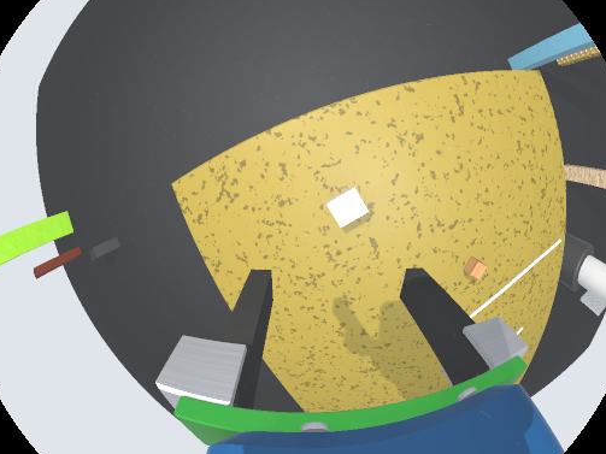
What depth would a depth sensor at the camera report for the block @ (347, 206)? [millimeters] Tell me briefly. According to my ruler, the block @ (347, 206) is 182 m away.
That 182 m doesn't fit this picture. I'd estimate 182 millimetres.
